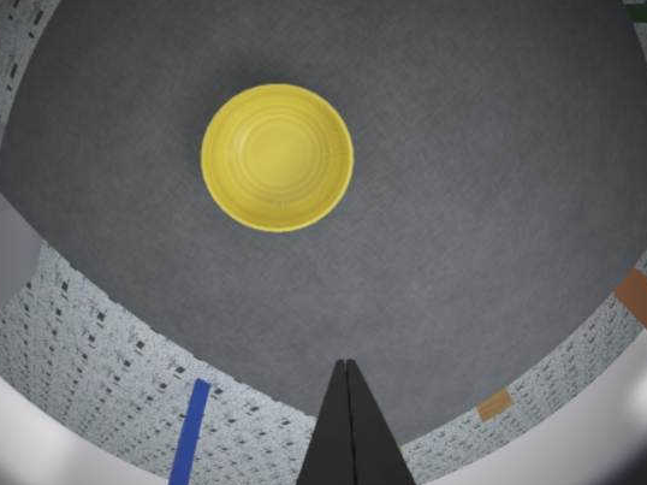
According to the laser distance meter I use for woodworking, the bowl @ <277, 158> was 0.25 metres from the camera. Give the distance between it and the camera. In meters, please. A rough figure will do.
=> The camera is separated from the bowl @ <277, 158> by 0.25 metres.
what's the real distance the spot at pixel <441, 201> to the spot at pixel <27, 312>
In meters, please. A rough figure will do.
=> Between the spot at pixel <441, 201> and the spot at pixel <27, 312>, the distance is 2.46 metres.
